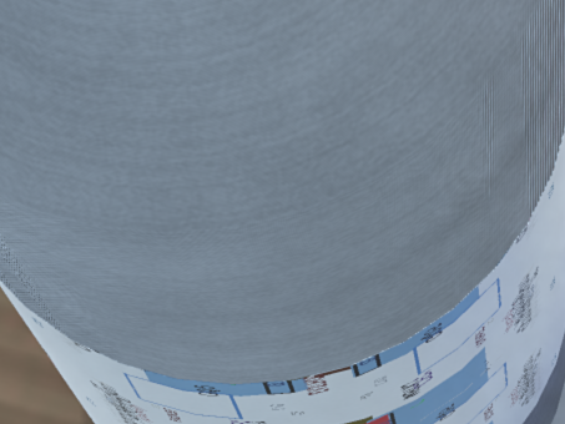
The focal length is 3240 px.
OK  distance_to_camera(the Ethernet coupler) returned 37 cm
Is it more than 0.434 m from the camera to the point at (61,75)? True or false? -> false
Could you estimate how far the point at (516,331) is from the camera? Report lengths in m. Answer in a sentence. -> The distance between the lens and the point at (516,331) is 0.475 m.
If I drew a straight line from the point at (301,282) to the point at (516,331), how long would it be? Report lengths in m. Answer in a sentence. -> A string stretched from the point at (301,282) to the point at (516,331) would measure 0.1 m.
